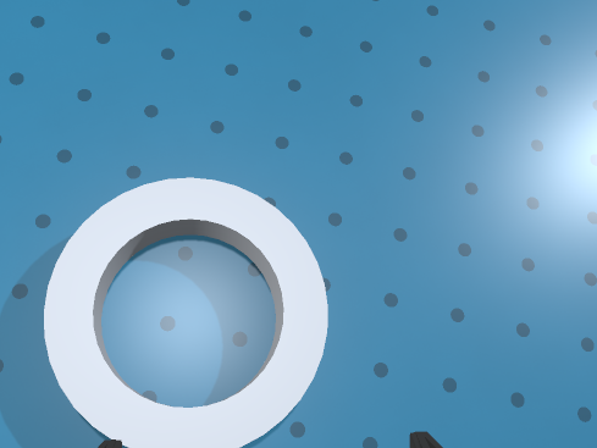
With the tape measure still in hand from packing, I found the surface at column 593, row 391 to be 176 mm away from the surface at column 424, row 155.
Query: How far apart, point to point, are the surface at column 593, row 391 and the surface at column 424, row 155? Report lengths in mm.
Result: 176 mm
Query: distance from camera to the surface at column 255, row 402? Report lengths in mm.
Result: approx. 310 mm
